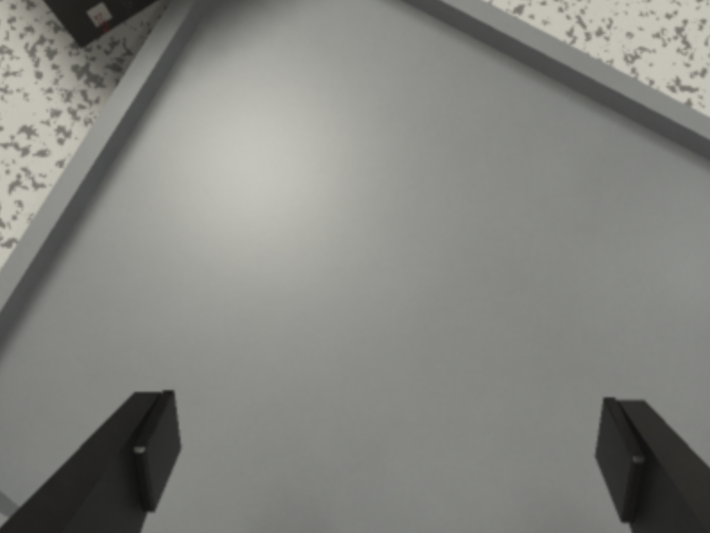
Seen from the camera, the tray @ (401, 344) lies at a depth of 25.2 cm.
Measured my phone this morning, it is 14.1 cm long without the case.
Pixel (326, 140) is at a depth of 26.2 cm.
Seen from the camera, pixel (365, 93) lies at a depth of 26.5 cm.
